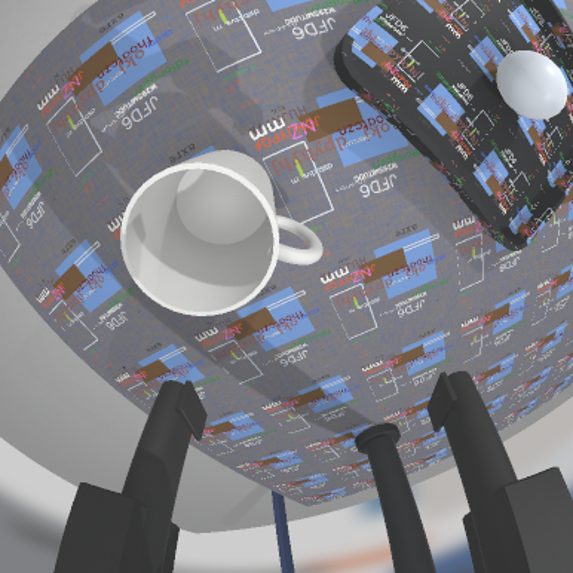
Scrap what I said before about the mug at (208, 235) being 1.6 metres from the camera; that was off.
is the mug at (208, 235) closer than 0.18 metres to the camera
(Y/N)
N
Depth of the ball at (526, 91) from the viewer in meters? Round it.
approx. 0.14 metres
